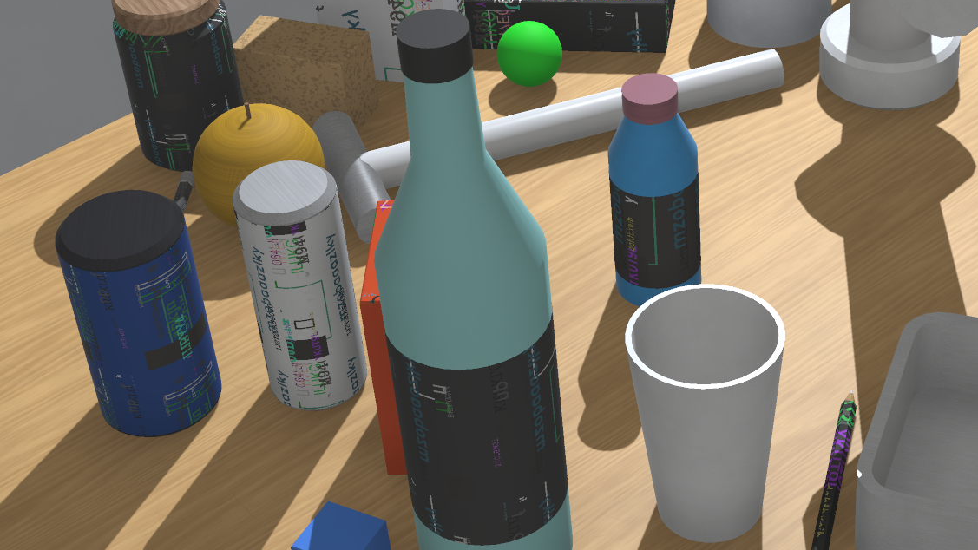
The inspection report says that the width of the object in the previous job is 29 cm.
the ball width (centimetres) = 4
